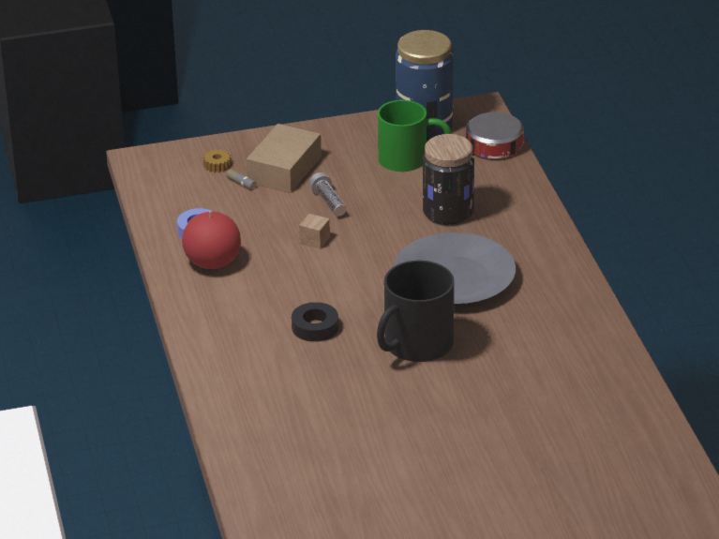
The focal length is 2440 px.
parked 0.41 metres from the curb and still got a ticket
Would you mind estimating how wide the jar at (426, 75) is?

0.08 metres

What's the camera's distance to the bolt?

3.51 metres

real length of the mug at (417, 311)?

0.13 metres

